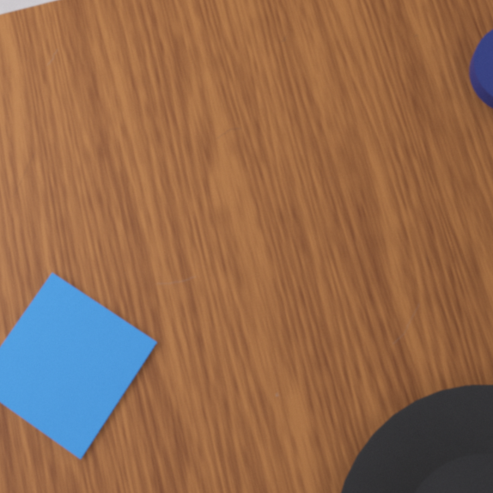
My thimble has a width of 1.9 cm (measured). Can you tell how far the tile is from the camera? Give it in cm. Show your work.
True span ≈ 9.4 cm
Opposite edges: (12, 329), (119, 400)
Span in pixels = sqrt((119 - 12)^2 + (400 - 329)^2) = 128 px
Focal length ≈ 880 px
Depth = focal length * true span / span in pixels = 880 * 9.4 / 128 = 64.6 cm
